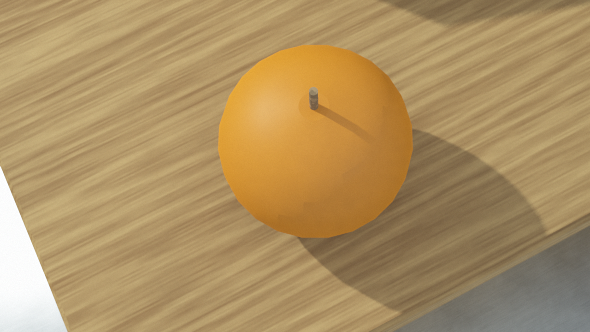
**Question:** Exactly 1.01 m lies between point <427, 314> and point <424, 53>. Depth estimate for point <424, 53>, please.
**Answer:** about 0.39 m

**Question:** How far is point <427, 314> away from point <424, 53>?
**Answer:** 1.01 m

